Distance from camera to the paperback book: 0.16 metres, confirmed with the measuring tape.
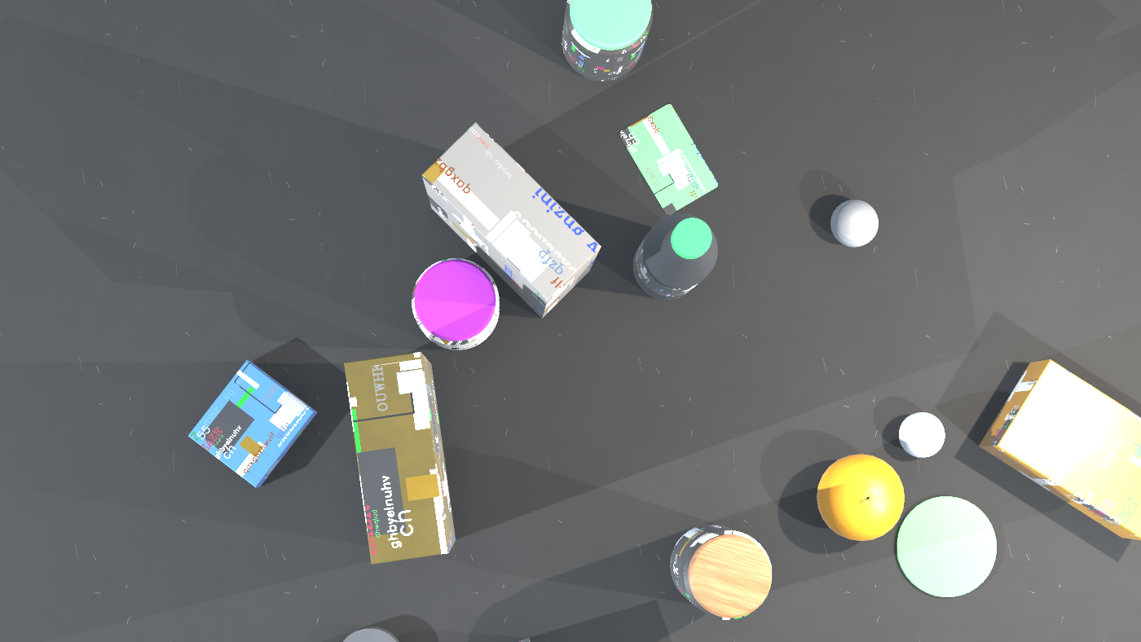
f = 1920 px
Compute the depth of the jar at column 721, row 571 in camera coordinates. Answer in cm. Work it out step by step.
Real span ≈ 7.0 cm
Edge pixels: (693, 604), (749, 536)
Span in pixels = √((749 - 693)² + (604 - 536)²) = 88 px
Distance from the camera = focal length × real span / span in pixels = 1920 × 7.0 / 88 = 152.7 cm
